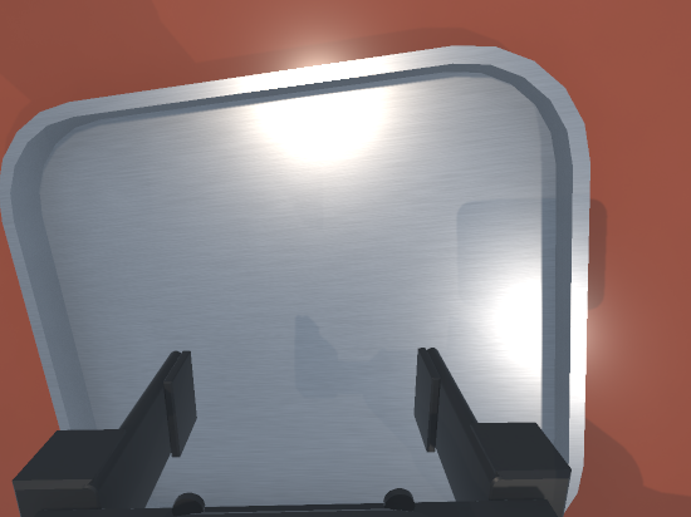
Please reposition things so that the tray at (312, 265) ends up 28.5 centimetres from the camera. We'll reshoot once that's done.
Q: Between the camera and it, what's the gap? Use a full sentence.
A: Along the camera's viewing axis, the tray at (312, 265) is 21.2 centimetres out.
